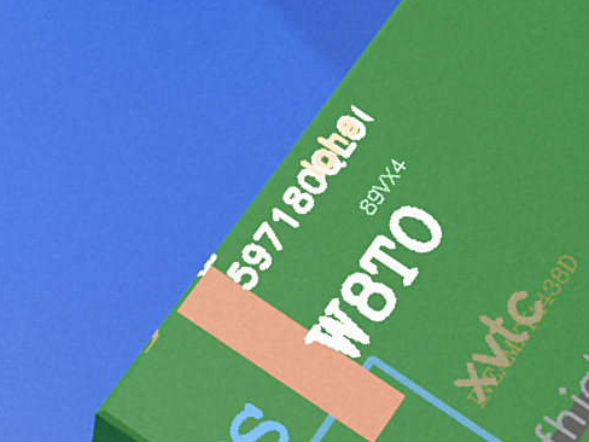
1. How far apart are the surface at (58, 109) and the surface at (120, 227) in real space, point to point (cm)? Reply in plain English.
Going straight from the surface at (58, 109) to the surface at (120, 227) covers 3 cm.
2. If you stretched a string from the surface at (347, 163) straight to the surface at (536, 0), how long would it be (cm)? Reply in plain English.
The segment joining the surface at (347, 163) and the surface at (536, 0) has a length of 4 cm.
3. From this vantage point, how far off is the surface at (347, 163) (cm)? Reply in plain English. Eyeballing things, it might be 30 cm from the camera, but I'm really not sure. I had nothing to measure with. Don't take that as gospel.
The surface at (347, 163) has a depth from the camera of 31 cm.
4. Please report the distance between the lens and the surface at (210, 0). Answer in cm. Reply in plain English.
The z-distance from the camera to the surface at (210, 0) is 55 cm.
